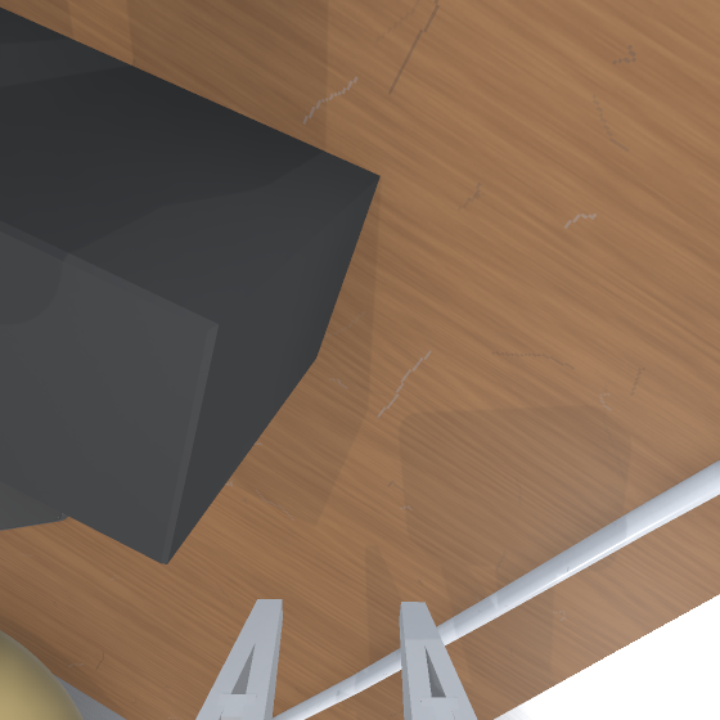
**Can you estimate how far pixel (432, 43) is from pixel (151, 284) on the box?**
7.1 cm

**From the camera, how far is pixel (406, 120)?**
11.4 cm

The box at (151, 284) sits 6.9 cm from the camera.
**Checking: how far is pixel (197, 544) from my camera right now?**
20.9 cm

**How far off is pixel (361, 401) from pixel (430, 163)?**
6.3 cm

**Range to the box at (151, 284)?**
6.9 cm

